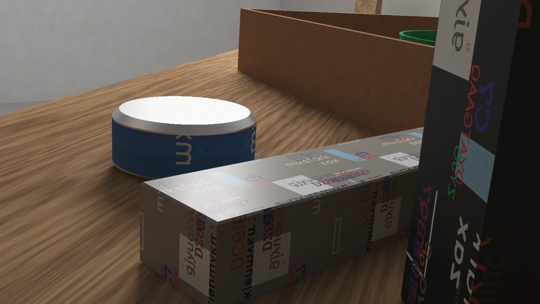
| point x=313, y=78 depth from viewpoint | 569 millimeters. |
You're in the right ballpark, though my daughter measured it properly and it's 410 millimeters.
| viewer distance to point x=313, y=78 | 410 millimeters. |
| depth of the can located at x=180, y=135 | 233 millimeters. |
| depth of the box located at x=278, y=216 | 160 millimeters. |
